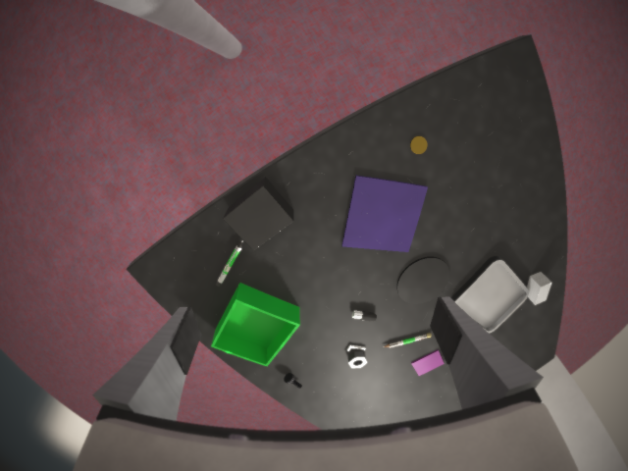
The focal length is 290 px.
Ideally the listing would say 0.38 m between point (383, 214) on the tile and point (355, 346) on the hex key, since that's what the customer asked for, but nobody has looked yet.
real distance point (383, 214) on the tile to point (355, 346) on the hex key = 0.27 m
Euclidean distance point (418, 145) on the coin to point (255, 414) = 2.65 m
